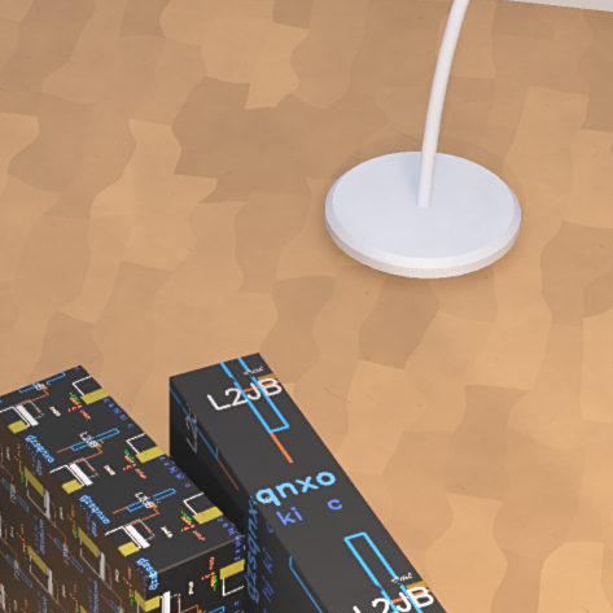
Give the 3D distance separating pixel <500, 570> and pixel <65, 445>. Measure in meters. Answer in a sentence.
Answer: Measured point to point, pixel <500, 570> and pixel <65, 445> are 0.34 meters apart.
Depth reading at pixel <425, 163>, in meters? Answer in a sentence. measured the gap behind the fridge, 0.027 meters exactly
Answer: The distance between the lens and pixel <425, 163> is 2.04 meters.
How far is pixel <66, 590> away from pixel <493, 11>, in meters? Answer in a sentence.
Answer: The direct distance between pixel <66, 590> and pixel <493, 11> works out to 0.84 meters.
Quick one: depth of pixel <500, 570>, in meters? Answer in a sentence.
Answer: Measured from the camera, pixel <500, 570> is 1.8 meters away.
